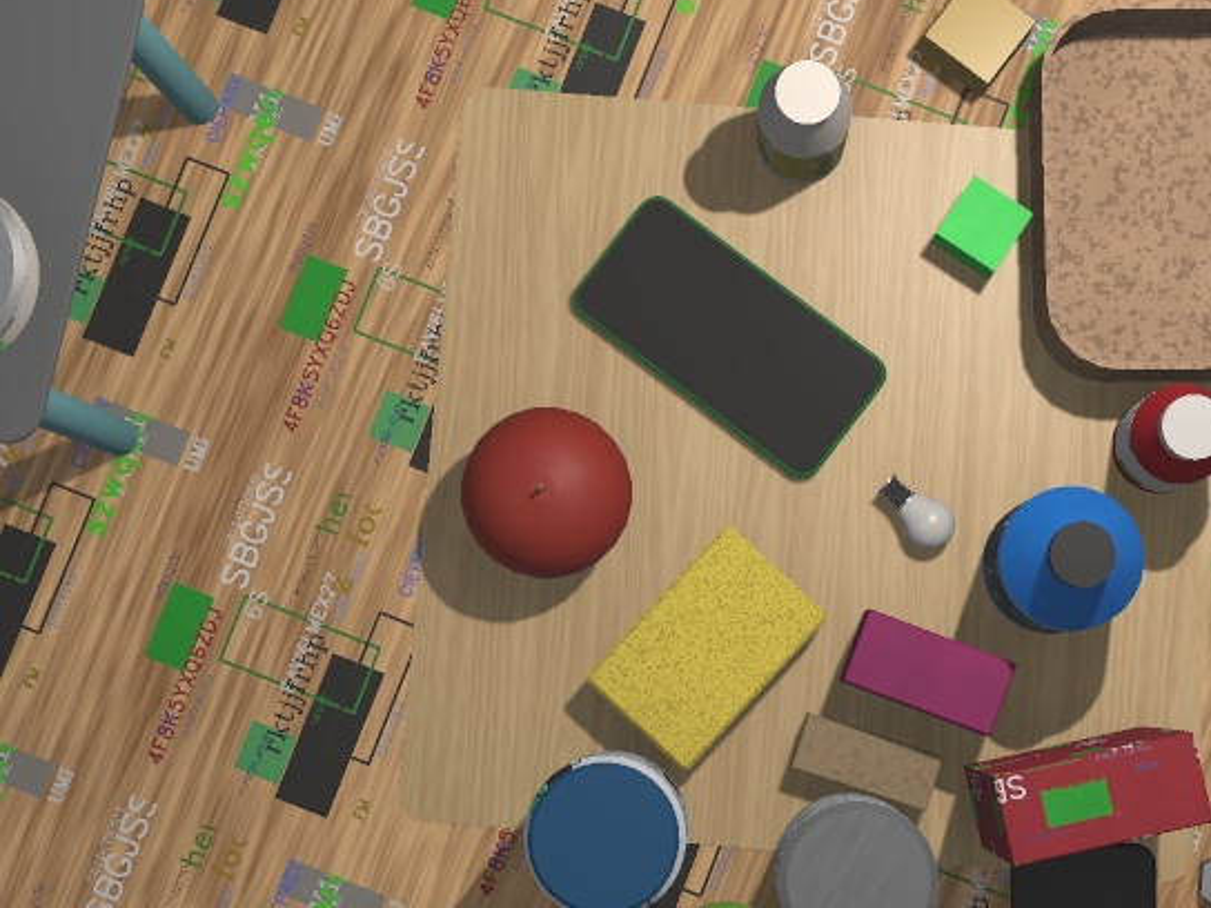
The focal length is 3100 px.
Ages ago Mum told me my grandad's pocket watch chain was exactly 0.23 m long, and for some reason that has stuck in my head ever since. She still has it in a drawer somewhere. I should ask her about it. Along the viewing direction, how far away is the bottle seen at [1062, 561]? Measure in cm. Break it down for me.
Actual size ≈ 6.6 cm
Edge pixels: (1031, 498), (1095, 625)
Size in the image = √((1095 − 1031)² + (625 − 498)²) = 142 px
Distance from the camera = focal length × actual size ÷ size in the image = 3100 × 6.6 ÷ 142 = 144.1 cm
